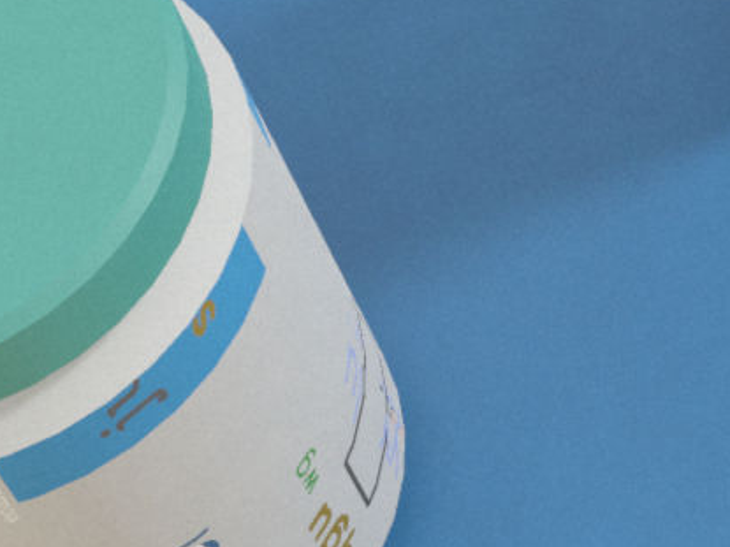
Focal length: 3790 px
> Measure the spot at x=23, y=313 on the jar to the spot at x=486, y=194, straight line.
13.7 centimeters
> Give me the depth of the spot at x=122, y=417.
49.8 centimeters
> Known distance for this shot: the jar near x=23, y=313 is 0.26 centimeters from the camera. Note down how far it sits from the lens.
It looks closer to 48.1 centimeters, so I'd double-check that 0.26 centimeters.
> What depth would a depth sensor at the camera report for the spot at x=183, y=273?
49.8 centimeters
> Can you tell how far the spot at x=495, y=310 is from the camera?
58.9 centimeters
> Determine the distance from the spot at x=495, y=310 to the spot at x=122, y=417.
10.6 centimeters
